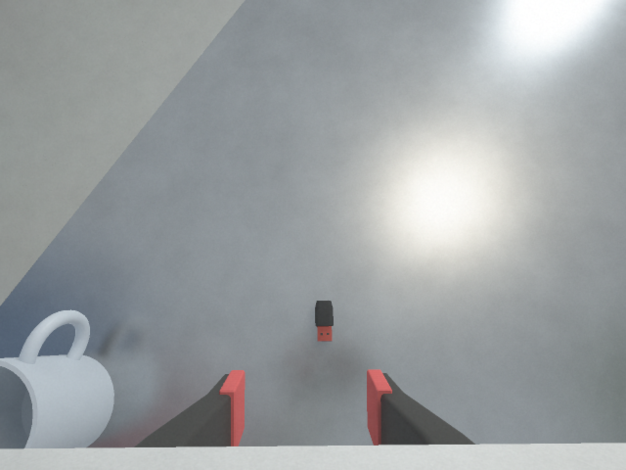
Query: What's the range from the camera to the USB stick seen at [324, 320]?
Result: Roughly 31.5 cm
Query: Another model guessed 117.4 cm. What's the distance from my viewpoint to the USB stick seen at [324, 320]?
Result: Roughly 31.5 cm
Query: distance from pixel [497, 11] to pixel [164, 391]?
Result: Roughly 48.5 cm
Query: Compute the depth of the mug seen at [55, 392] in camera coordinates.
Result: Roughly 25.3 cm
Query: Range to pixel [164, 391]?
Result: Roughly 31.5 cm
